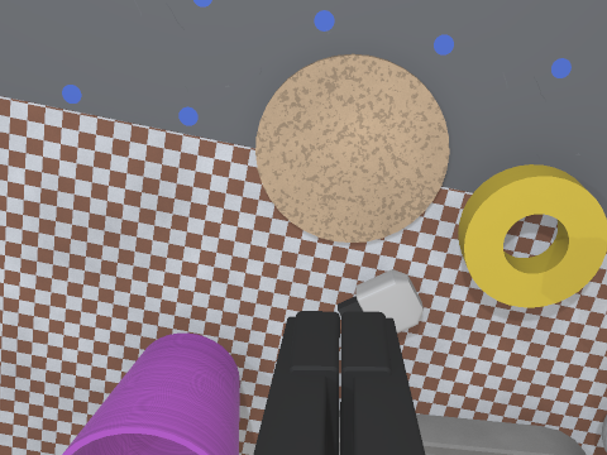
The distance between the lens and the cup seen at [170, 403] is 317 millimeters.
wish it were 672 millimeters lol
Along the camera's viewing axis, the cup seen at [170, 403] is 317 millimeters out.
